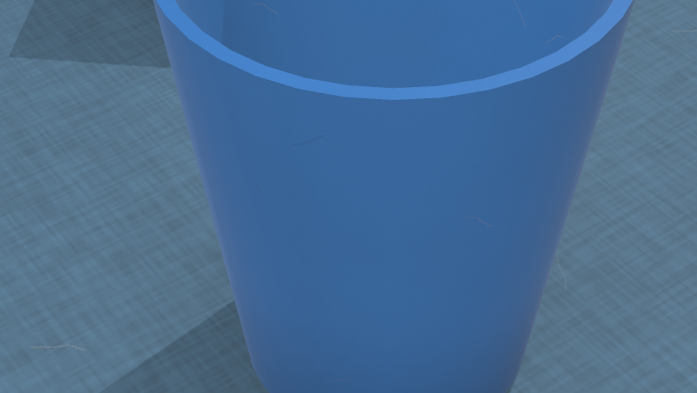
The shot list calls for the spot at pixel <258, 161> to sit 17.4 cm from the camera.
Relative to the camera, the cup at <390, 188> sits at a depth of 26.2 cm.
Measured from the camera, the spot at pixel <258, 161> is 26.8 cm away.
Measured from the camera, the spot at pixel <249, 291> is 30.6 cm away.
